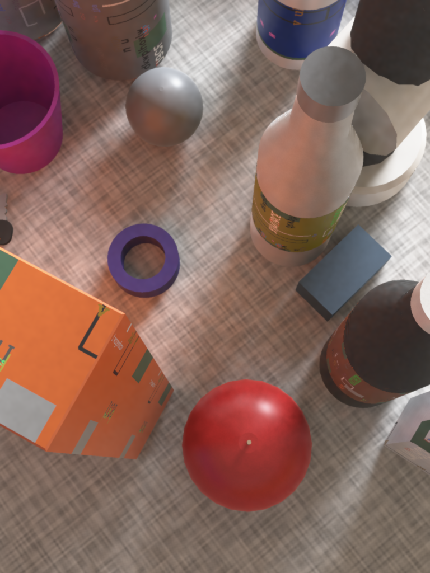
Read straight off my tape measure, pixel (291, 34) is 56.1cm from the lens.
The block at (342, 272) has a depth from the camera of 54.4cm.
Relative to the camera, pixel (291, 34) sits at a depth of 56.1cm.
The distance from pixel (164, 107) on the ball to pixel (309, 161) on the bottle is 17cm.
